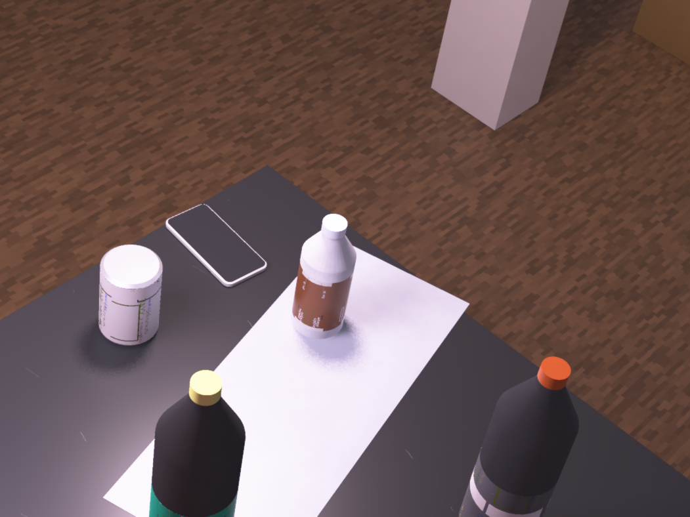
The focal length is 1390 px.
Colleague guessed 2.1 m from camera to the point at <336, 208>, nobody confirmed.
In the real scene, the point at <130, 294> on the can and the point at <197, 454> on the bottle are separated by 0.4 m, point to point.
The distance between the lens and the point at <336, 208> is 2.9 m.
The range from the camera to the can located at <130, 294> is 1.7 m.
